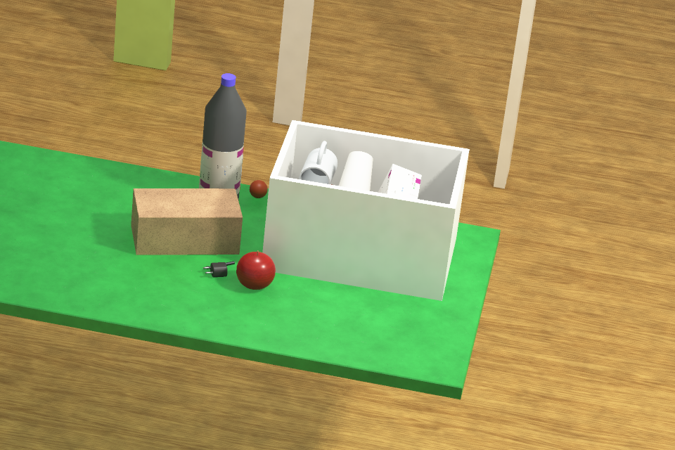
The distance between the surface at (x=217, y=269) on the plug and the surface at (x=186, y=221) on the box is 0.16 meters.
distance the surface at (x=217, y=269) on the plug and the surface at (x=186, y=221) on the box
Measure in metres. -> 0.16 meters.
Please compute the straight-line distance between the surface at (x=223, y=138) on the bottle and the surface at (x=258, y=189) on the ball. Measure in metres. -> 0.25 meters.
